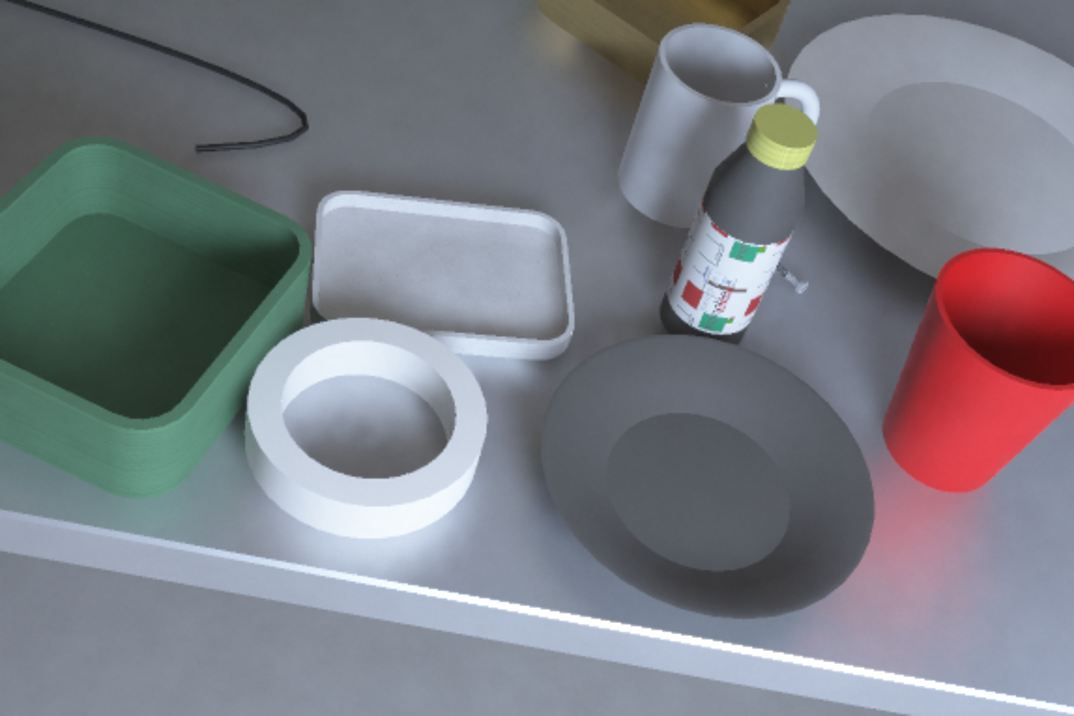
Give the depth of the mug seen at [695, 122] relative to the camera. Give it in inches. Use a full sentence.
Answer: Along the camera's viewing axis, the mug seen at [695, 122] is 29.6 in out.
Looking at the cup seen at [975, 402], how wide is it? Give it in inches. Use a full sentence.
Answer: In reality, the cup seen at [975, 402] is 3.1 in wide.
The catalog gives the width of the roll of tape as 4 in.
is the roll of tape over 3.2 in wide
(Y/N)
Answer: Y
